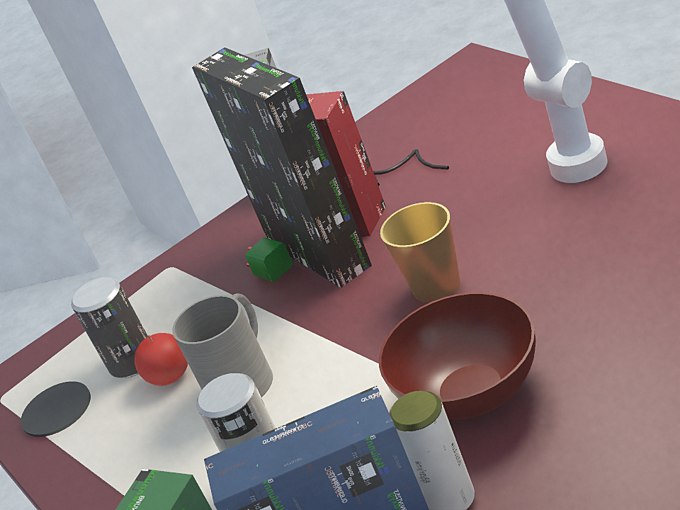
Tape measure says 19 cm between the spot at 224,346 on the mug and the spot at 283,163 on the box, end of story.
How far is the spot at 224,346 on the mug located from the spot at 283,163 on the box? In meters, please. 0.19m
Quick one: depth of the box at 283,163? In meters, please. ~1.172m
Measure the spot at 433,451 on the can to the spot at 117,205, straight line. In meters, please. ~1.79m
